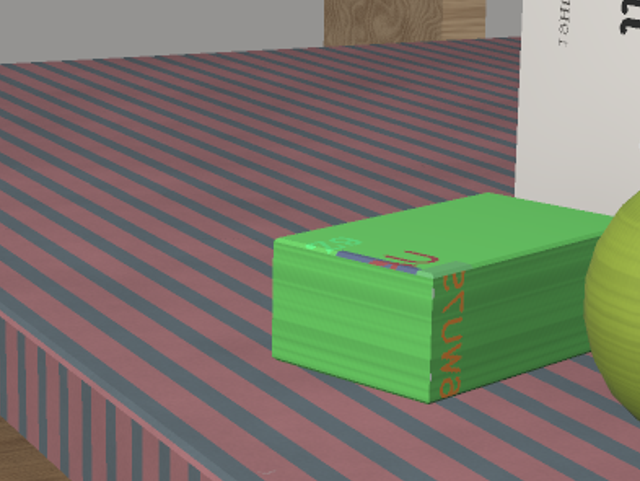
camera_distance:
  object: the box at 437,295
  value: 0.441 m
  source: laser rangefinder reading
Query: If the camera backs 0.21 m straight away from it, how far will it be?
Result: 0.651 m
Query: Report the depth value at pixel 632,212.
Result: 0.409 m
